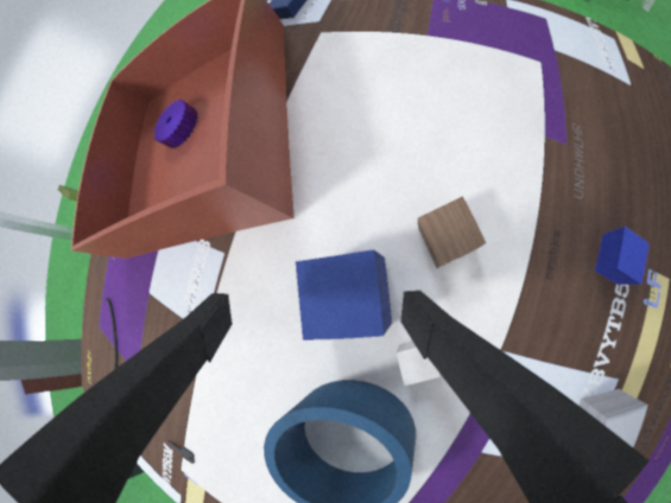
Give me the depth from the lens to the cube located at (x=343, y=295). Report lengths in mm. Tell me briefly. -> Roughly 138 millimeters.
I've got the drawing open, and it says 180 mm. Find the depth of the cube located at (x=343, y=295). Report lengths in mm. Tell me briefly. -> It's 180 millimeters away.
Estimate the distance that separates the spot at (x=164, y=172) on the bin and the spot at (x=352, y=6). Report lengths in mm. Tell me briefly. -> I get 376 millimeters.
